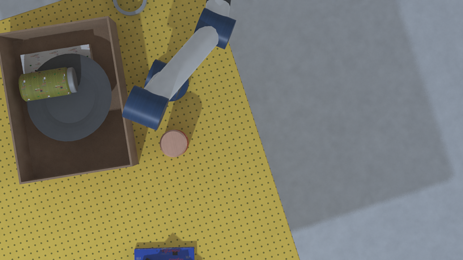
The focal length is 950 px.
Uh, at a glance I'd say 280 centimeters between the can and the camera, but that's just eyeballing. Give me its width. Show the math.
Distance ≈ 256.3 cm
Opposite edges: (159, 143), (188, 143)
Apparent size = 188 - 159 = 29 px
True size = distance * apparent size / focal length = 256.3 * 29 / 950 = 7.8 cm
